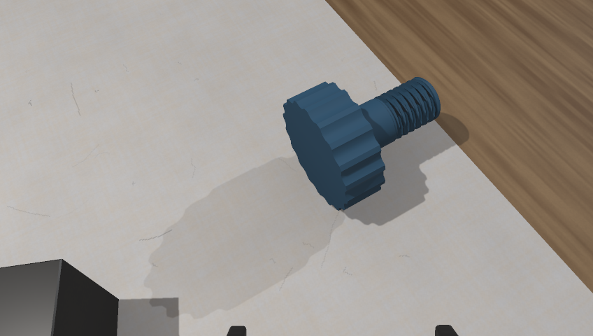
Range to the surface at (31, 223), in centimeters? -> 19.4 centimeters
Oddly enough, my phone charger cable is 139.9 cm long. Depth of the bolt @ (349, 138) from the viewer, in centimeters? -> 15.7 centimeters
